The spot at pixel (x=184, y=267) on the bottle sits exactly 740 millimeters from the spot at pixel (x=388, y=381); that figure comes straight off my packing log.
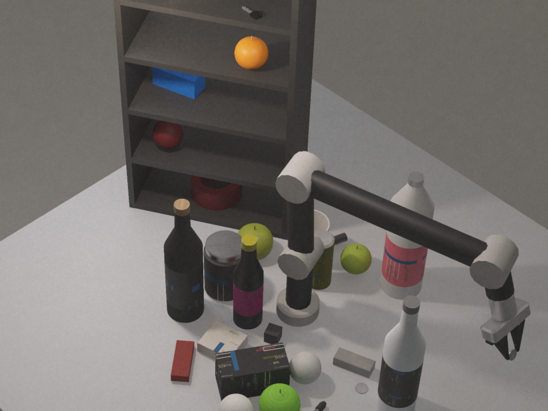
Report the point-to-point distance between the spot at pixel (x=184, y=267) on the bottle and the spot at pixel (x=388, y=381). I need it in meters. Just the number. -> 0.74
